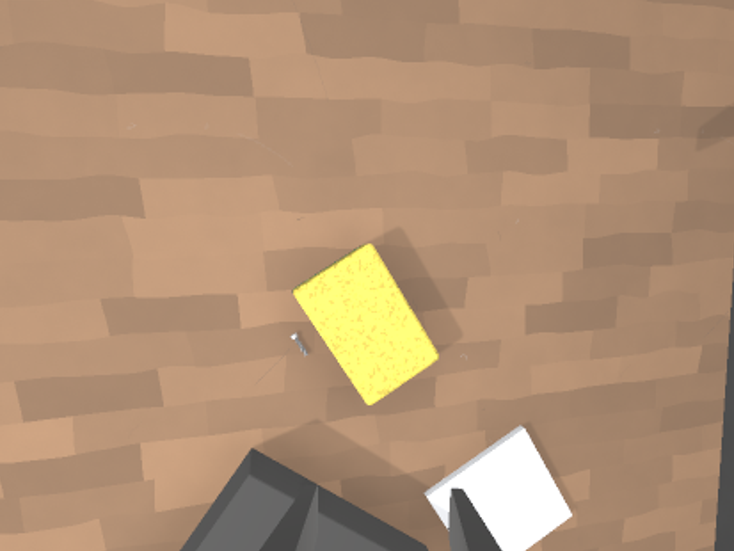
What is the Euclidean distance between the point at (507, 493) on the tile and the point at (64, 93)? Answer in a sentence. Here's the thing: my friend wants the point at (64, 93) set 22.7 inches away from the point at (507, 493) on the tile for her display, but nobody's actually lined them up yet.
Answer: The distance from the point at (507, 493) on the tile to the point at (64, 93) is 16.3 inches.
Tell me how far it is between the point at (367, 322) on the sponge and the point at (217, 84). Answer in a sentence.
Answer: The point at (367, 322) on the sponge and the point at (217, 84) are 7.1 inches apart.
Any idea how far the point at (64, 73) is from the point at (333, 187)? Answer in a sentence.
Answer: Taking depth into account, the point at (64, 73) and the point at (333, 187) are 6.7 inches apart.
